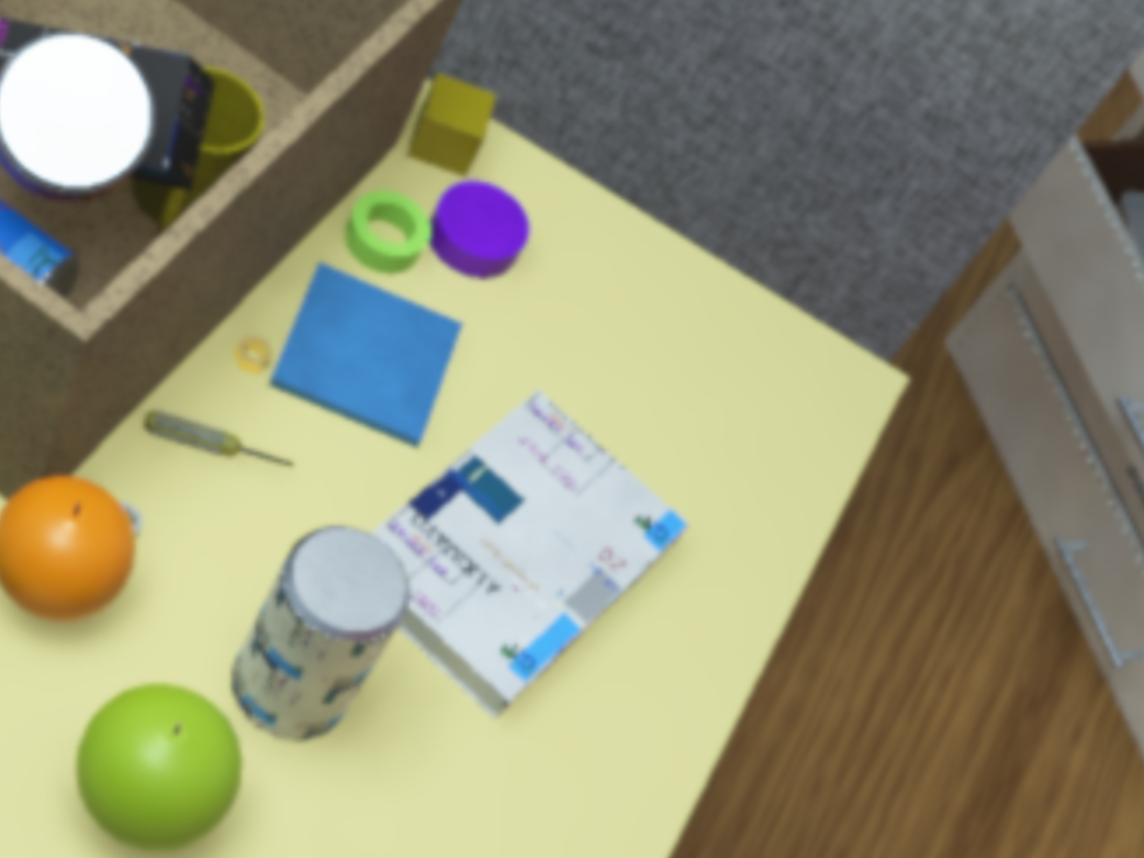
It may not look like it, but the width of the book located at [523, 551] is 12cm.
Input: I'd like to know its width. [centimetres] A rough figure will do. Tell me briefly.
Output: 12cm
